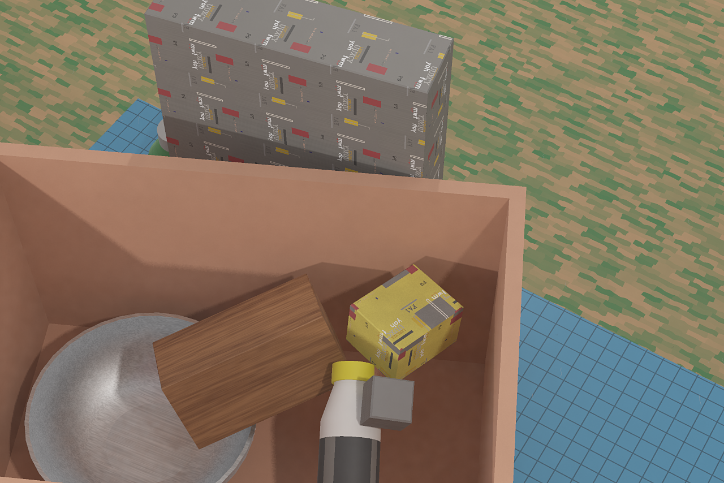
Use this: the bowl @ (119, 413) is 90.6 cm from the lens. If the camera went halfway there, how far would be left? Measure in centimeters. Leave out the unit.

45.3

